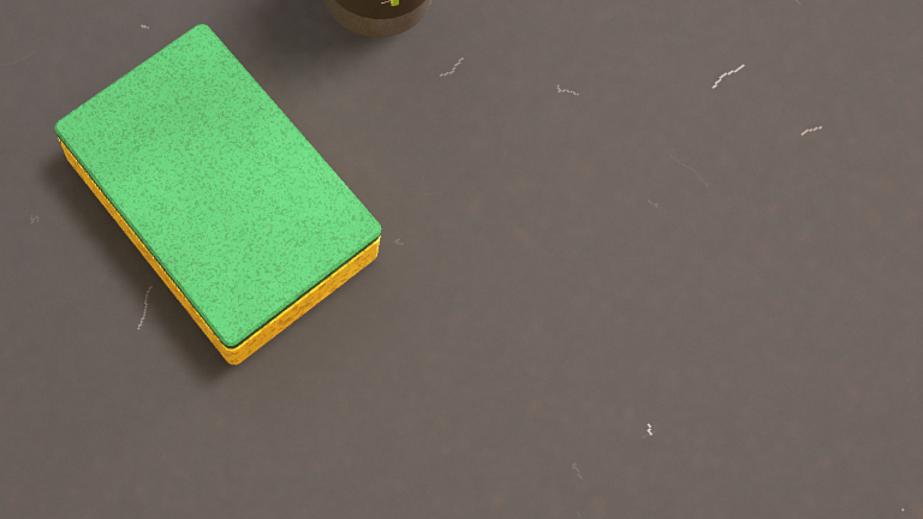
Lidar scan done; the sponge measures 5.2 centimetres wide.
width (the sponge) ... 5.2 centimetres
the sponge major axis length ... 8 centimetres
